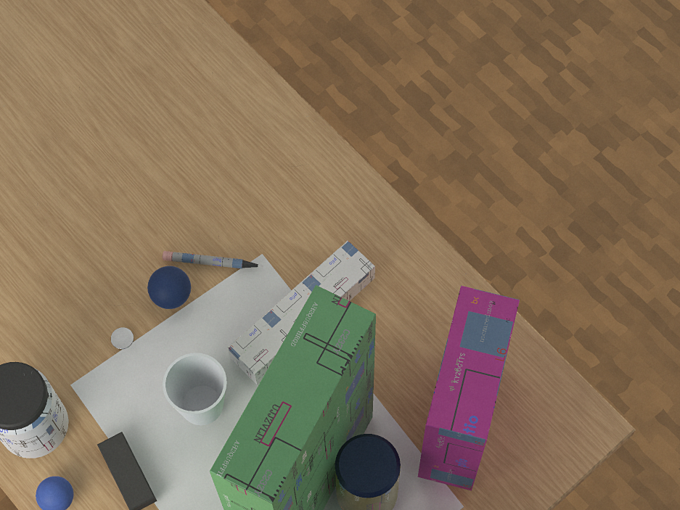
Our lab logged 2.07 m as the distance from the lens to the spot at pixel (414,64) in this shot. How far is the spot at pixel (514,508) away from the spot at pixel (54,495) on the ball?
0.41 m

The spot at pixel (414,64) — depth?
2.07 m

